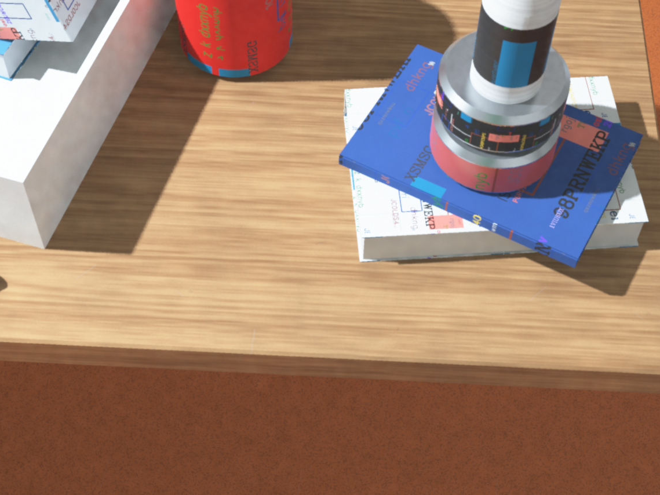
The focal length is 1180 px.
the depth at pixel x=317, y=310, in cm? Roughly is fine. 79
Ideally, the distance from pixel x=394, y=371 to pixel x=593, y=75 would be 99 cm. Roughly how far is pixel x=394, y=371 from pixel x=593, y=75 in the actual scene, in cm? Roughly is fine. 30
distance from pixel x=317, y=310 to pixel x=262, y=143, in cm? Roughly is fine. 15
